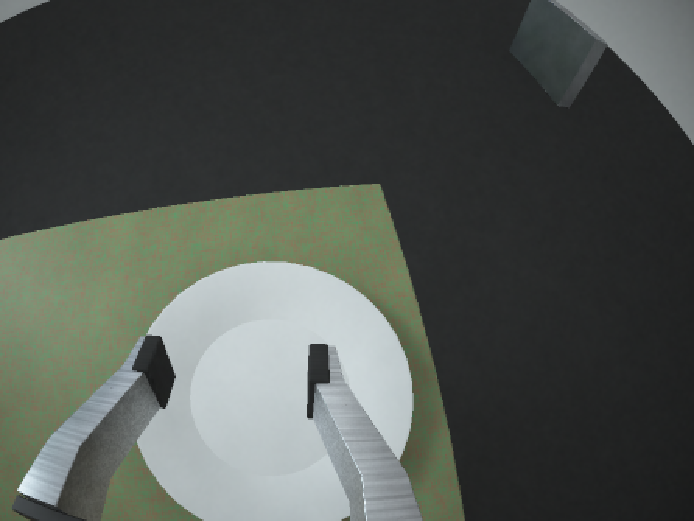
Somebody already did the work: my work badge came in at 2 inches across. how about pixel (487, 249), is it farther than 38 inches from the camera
yep
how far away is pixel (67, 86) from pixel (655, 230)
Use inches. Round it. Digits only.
141
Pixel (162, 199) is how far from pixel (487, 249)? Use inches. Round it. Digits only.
48
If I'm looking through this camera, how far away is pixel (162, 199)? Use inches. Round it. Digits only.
46
